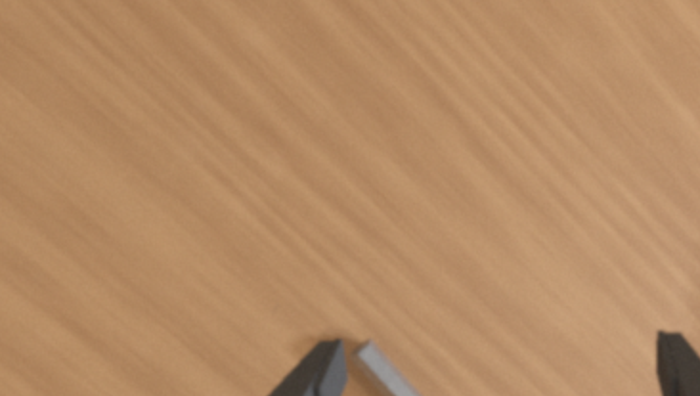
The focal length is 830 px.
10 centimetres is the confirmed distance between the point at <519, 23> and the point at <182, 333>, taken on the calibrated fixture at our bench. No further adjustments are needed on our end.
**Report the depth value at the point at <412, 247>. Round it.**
about 18 centimetres

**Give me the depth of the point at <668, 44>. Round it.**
about 20 centimetres

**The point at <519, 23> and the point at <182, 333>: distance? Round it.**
10 centimetres

